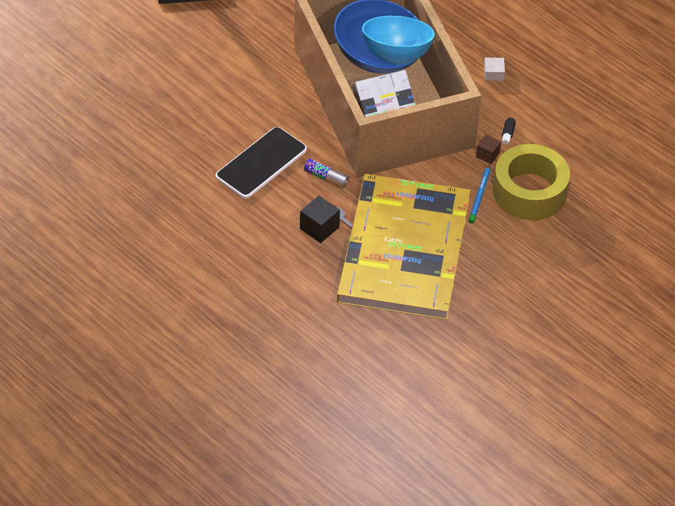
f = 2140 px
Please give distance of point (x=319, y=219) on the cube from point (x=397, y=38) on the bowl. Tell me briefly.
Approximately 0.4 metres.
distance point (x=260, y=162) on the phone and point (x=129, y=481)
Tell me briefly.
Approximately 0.6 metres.
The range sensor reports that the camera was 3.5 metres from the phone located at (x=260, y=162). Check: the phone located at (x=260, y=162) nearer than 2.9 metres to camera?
no
